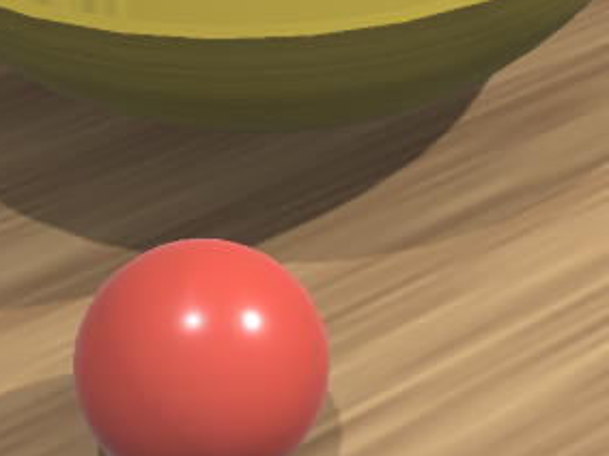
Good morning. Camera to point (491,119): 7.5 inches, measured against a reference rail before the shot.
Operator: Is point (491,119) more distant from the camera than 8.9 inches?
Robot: Nope.
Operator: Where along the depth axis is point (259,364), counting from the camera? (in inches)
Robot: About 5.2 inches.
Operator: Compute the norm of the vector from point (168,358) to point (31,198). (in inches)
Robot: About 2.3 inches.
